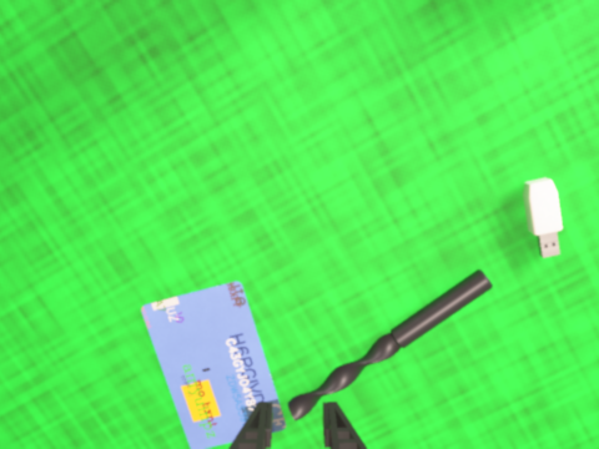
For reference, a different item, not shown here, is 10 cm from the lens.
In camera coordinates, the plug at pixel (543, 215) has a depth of 27 cm.
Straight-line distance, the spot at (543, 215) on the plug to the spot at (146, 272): 19 cm.
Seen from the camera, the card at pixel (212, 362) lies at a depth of 30 cm.
